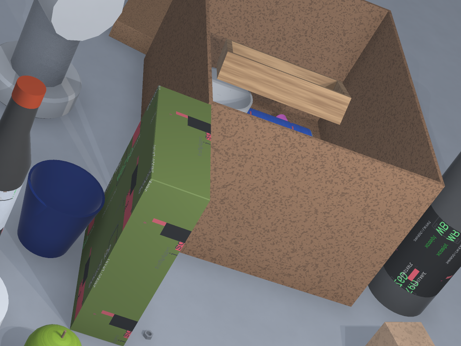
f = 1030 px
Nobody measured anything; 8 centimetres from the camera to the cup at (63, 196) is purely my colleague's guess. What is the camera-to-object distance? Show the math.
Actual size: about 8.2 cm
Edges: (22, 202), (94, 217)
Size in the image = sqrt((94 - 22)^2 + (217 - 202)^2) = 74 px
Depth = focal length * actual size / size in the image = 1030 * 8.2 / 74 = 114.1 cm
